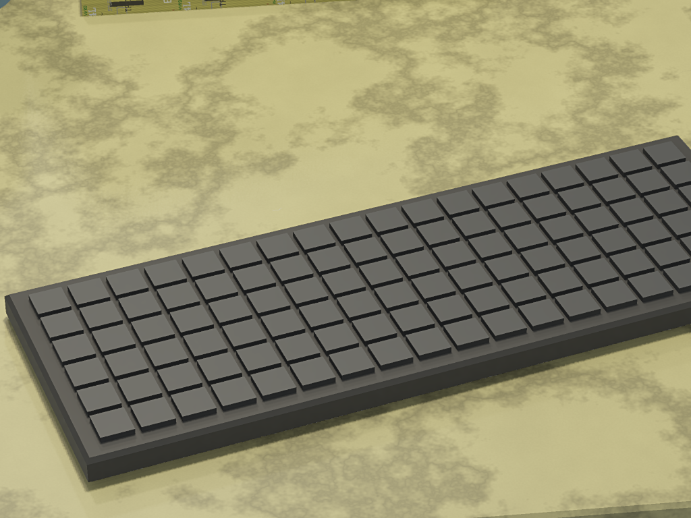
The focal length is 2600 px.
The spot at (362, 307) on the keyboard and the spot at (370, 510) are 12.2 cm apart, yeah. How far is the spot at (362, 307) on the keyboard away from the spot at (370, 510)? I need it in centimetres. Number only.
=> 12.2
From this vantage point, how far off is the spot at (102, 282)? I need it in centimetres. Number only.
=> 123.3
